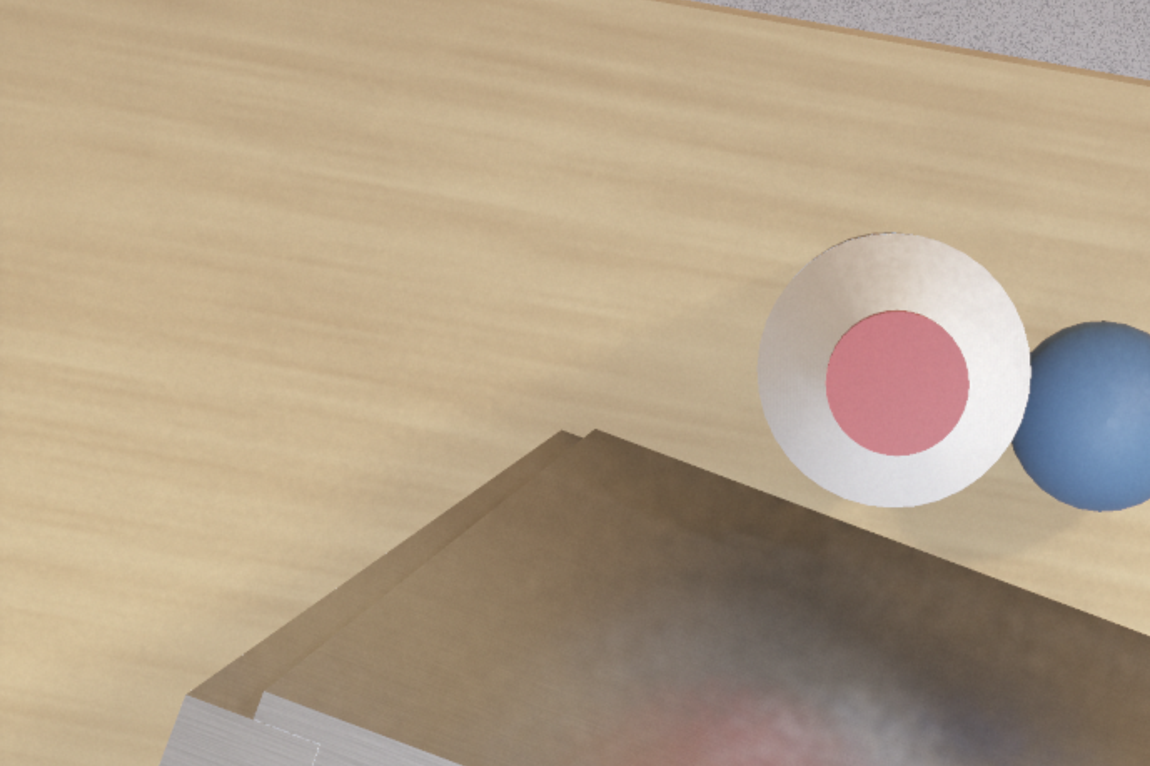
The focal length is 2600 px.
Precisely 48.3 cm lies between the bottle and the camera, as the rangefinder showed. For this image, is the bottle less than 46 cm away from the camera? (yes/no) No
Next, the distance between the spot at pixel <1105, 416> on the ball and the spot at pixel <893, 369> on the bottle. As the crow flies, the spot at pixel <1105, 416> on the ball to the spot at pixel <893, 369> on the bottle is 11.4 cm.
